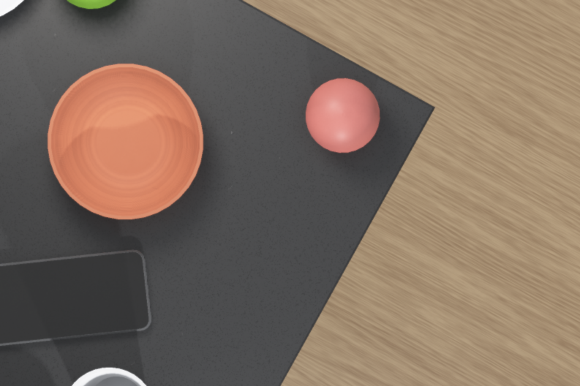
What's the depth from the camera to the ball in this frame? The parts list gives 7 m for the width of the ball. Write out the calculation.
7 m can't be right, so I'll go by the picture.
Actual size: about 6.5 cm
Edge pixels: (306, 115), (379, 115)
Apparent size = 379 - 306 = 73 px
Focal length: about 2480 px
Distance = focal length * actual size / apparent size = 2480 * 6.5 / 73 = 220.8 cm
